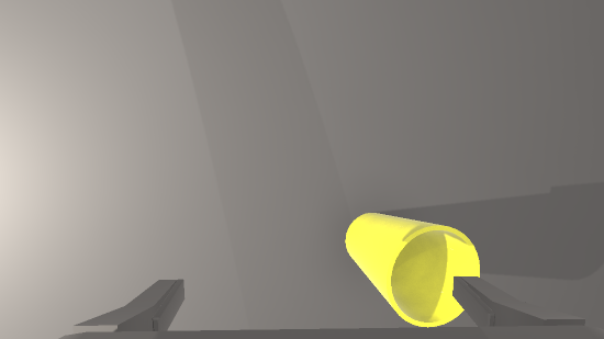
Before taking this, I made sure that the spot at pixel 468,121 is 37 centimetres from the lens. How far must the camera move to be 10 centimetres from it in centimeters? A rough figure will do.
Going by the figure you gave, it's 27 centimetres.
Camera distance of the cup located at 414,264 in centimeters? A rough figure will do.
32 centimetres.
